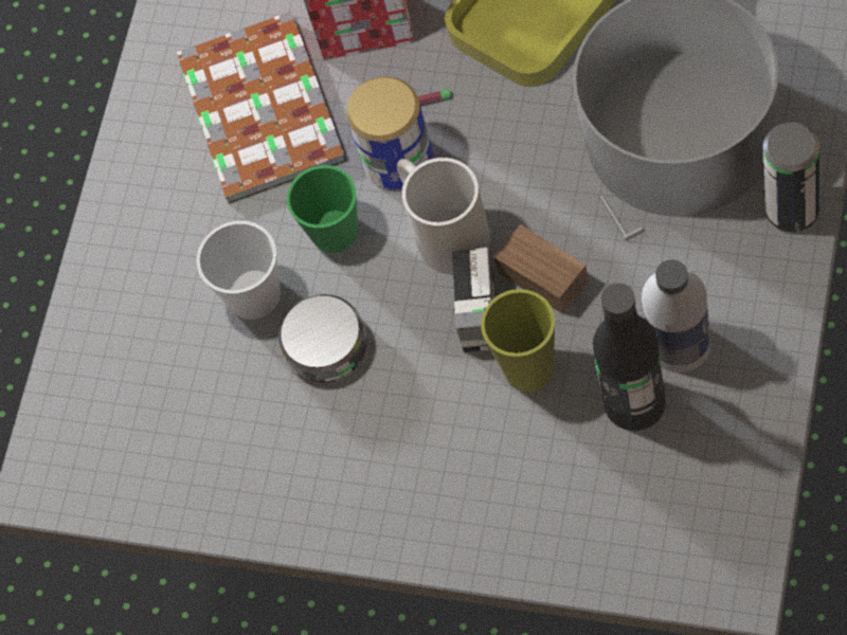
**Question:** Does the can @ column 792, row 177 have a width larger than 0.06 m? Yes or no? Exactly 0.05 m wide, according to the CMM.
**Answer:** no

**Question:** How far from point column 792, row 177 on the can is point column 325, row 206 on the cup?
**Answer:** 0.47 m

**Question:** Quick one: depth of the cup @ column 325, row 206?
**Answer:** 2.49 m

